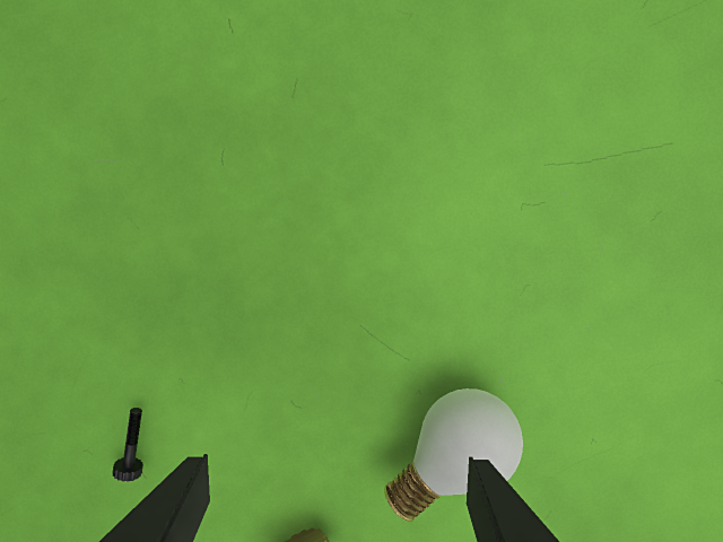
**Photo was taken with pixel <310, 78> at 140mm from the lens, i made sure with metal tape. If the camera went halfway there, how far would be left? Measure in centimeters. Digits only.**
7

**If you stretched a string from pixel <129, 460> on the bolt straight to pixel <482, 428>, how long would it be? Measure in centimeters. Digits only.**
9.8

